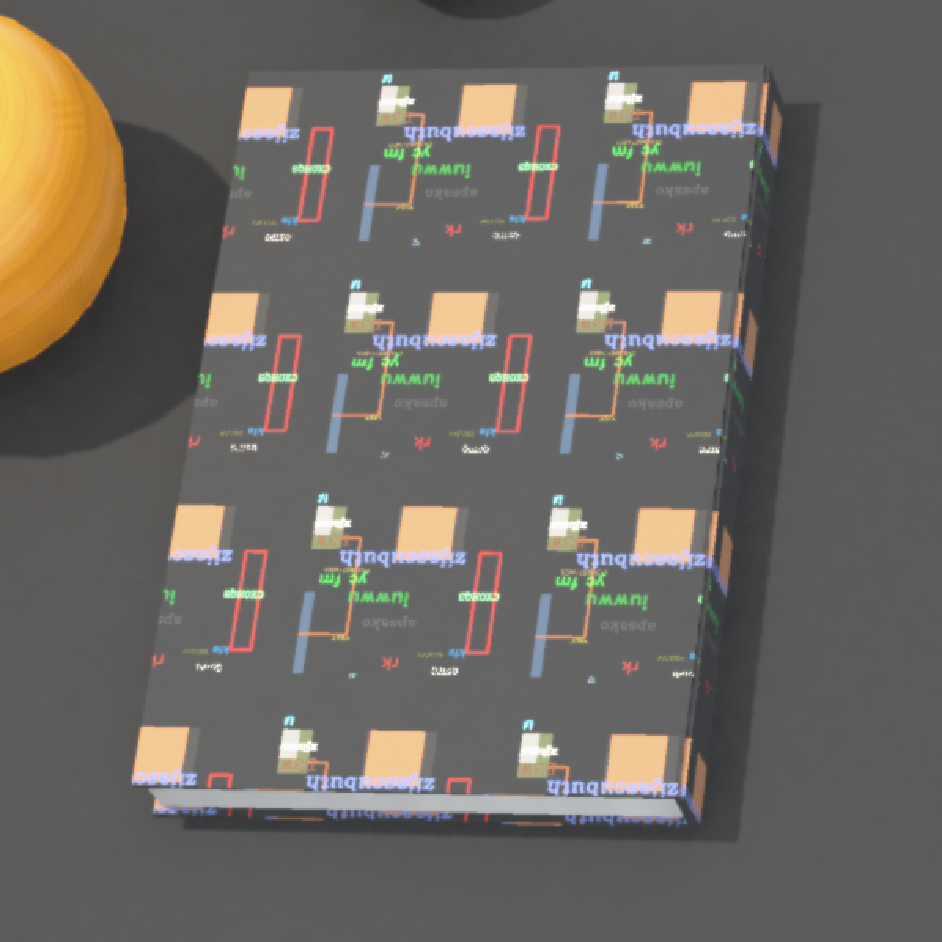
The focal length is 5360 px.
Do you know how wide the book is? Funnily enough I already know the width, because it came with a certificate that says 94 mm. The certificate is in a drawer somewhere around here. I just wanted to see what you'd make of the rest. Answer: 94 mm
